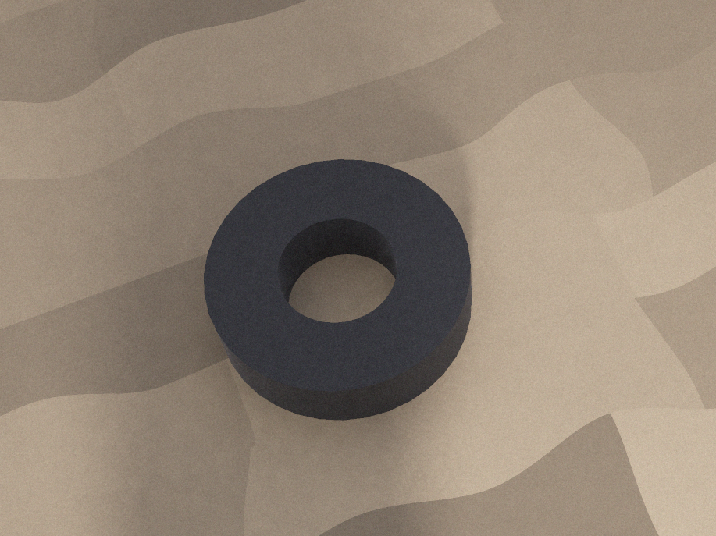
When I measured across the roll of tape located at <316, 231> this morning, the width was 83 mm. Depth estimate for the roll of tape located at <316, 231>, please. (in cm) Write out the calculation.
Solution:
Actual size ≈ 8.3 cm, as given
Edge pixels: (204, 289), (471, 289)
Size in the image = 471 - 204 = 267 px
Focal length ≈ 1190 px
Depth = focal length * actual size / size in the image = 1190 * 8.3 / 267 = 37.0 cm
